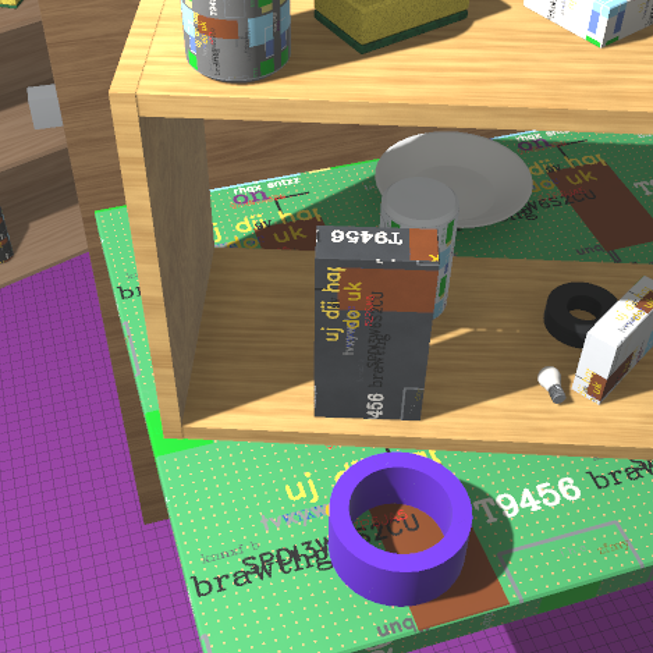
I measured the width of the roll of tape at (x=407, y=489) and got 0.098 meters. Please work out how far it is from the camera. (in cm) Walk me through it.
True size = 9.8 cm, as given
Endpoints: (329, 529), (469, 529)
Size in pixels = 469 - 329 = 140 px
Focal length ~ 1030 px
Depth = focal length * true size / size in pixels = 1030 * 9.8 / 140 = 72.1 cm
